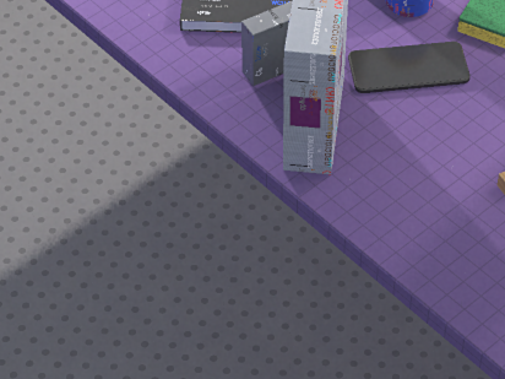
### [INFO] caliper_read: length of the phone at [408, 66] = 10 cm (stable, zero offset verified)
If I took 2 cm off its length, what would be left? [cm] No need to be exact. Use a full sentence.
It works out to 8 cm.

